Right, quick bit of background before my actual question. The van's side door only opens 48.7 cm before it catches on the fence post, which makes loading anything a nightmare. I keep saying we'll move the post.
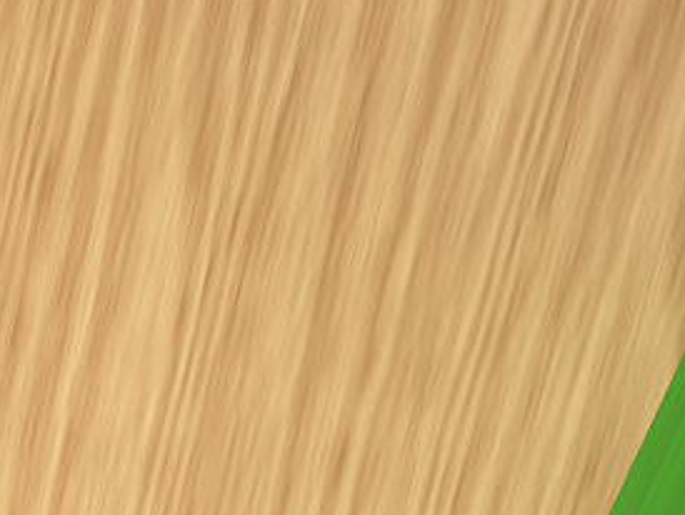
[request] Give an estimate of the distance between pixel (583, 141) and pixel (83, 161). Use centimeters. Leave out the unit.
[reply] 12.7
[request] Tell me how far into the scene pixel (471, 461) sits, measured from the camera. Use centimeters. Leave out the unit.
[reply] 32.1
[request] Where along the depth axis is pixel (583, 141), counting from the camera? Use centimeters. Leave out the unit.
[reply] 31.1
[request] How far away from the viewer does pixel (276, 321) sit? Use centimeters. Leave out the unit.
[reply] 31.4
